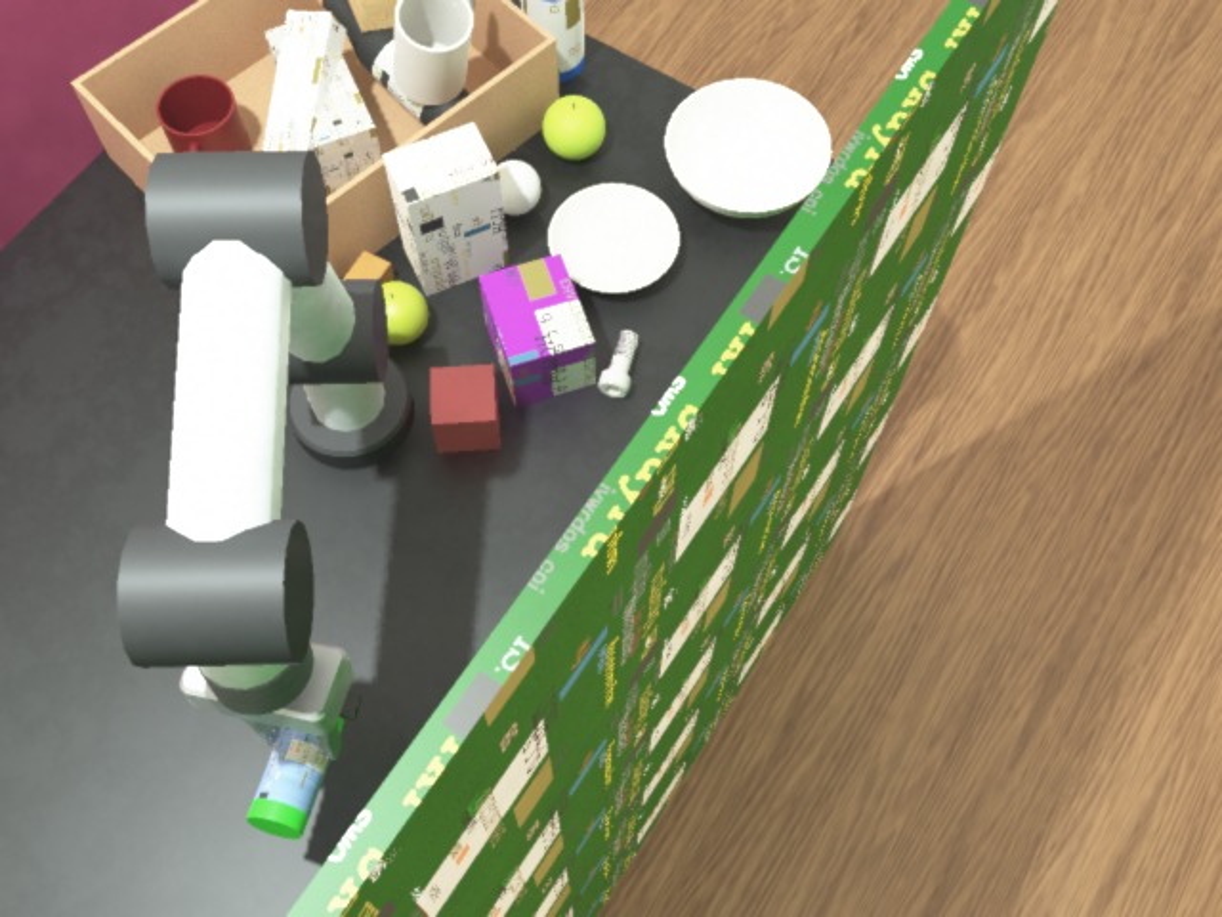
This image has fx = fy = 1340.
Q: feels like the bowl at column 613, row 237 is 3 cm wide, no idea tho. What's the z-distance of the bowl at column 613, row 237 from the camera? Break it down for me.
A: Actual span ≈ 13.7 cm
Edges: (548, 237), (678, 237)
Span in pixels = 678 - 548 = 130 px
Distance = focal length × actual span / span in pixels = 1340 × 13.7 / 130 = 141.2 cm
